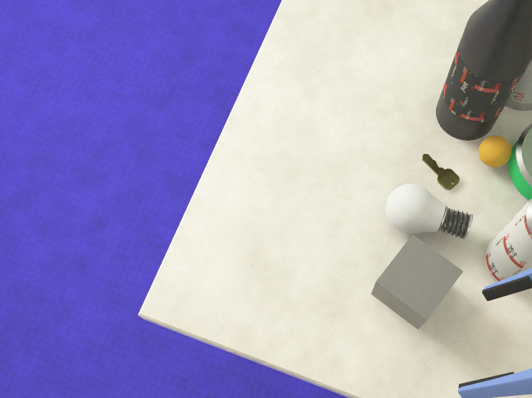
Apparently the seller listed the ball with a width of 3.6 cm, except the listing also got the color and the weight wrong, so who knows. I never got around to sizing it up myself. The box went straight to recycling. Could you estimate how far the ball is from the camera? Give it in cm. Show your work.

Actual size ≈ 2.9 cm
Opposite edges: (480, 144), (509, 158)
Size in the image = √((509 - 480)² + (158 - 144)²) = 32 px
Focal length ≈ 650 px
Depth = focal length · actual size / size in the image = 650 · 2.9 / 32 = 58.9 cm
